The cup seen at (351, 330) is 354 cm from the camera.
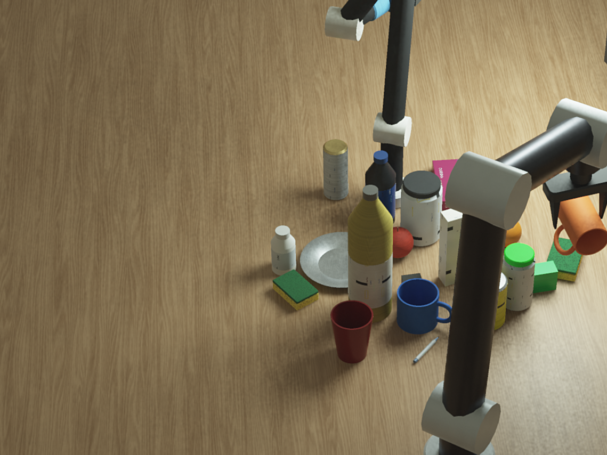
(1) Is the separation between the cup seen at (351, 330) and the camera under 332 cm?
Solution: Nope.
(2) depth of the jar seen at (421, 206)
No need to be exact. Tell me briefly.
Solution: In camera coordinates, the jar seen at (421, 206) has a depth of 380 cm.
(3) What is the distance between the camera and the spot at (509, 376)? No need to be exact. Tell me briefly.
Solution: Relative to the camera, the spot at (509, 376) sits at a depth of 358 cm.
